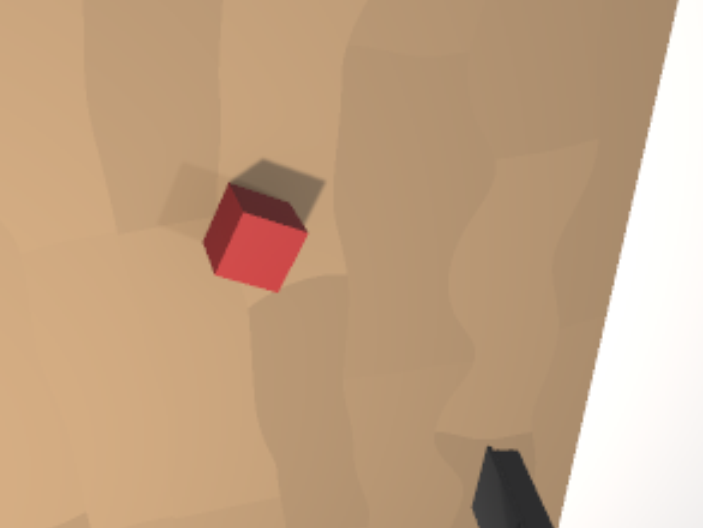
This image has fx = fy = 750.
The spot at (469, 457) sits 49 centimetres from the camera.
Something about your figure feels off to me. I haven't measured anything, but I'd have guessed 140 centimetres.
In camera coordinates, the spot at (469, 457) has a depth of 49 centimetres.
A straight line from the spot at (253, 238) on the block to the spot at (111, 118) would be 8 centimetres long.
